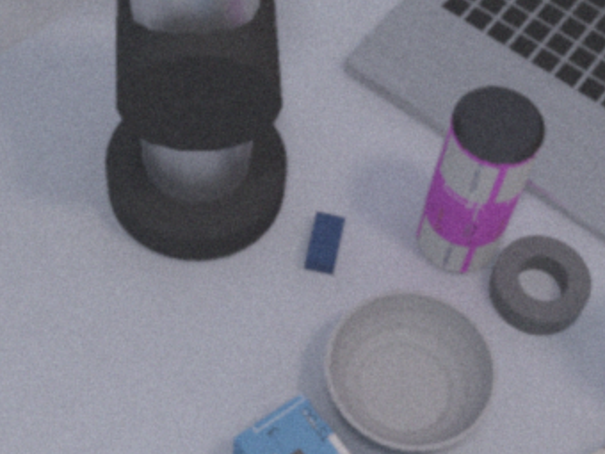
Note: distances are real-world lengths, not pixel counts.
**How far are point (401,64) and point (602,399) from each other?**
26.5 cm or so.

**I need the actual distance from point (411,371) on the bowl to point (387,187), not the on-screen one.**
Roughly 13.2 cm.

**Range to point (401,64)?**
The depth is 84.6 cm.

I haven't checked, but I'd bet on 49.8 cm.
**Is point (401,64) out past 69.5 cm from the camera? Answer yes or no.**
Yes

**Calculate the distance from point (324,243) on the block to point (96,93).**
19 cm

